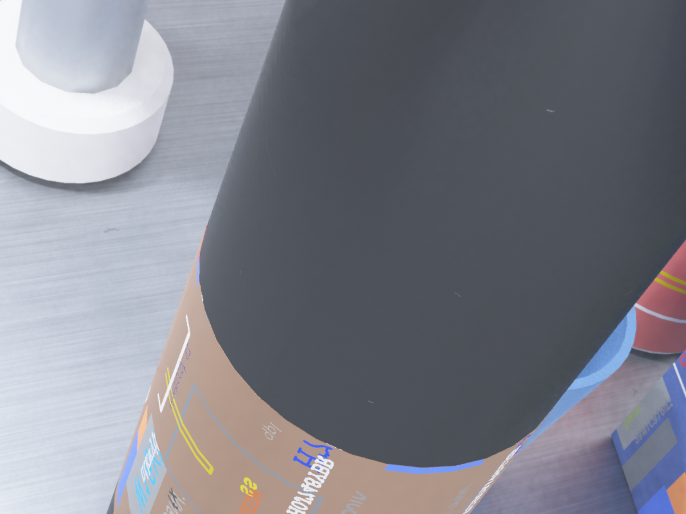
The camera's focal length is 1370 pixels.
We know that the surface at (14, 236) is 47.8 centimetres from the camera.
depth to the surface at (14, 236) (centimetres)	47.8
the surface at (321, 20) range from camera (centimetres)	23.1
